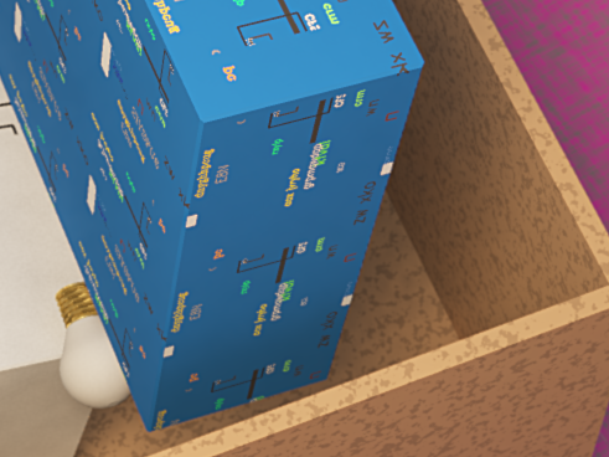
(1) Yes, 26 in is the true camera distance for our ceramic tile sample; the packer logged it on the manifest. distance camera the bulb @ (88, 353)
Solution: approximately 25.1 in
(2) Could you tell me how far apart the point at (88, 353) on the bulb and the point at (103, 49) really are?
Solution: approximately 4.4 in
